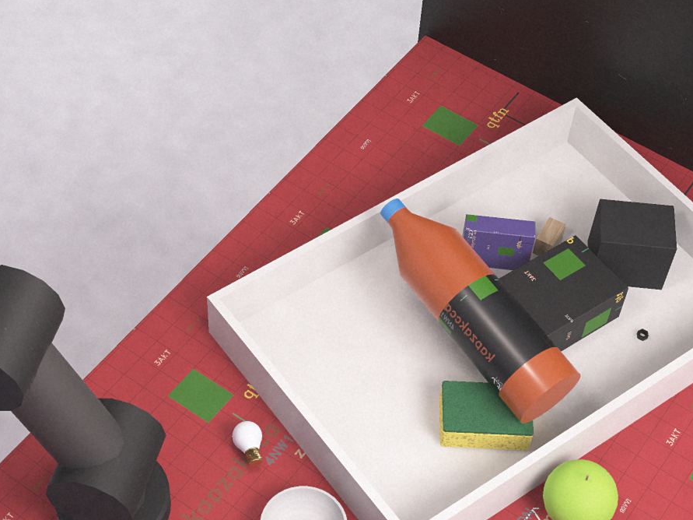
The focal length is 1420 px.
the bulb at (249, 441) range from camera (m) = 1.65
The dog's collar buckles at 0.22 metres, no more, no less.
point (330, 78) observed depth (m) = 2.93
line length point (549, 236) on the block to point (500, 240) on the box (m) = 0.08
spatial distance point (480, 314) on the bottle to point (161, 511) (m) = 0.43
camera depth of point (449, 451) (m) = 1.69
